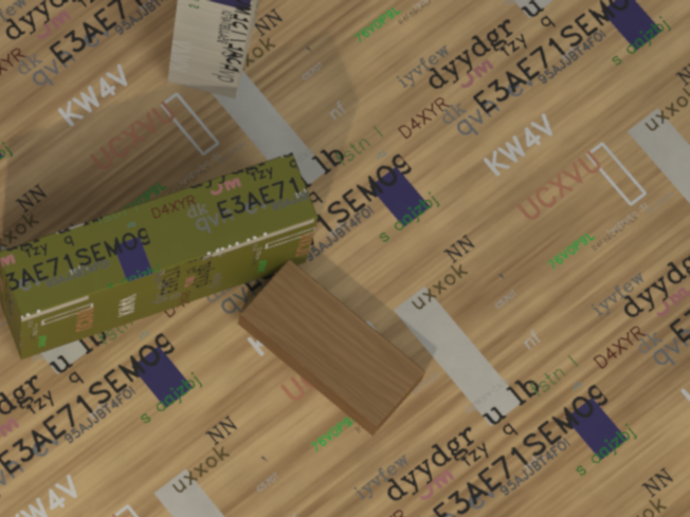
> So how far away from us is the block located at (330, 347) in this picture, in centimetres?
201 centimetres
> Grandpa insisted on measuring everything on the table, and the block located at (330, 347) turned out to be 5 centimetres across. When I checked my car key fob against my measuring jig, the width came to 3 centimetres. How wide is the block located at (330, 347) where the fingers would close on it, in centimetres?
5 centimetres
